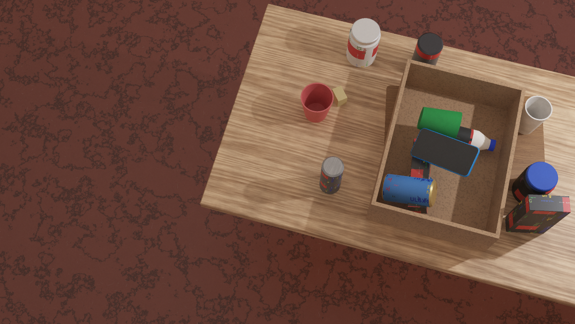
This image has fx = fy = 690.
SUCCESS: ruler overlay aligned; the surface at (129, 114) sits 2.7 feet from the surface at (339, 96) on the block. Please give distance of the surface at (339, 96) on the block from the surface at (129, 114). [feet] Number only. 2.7
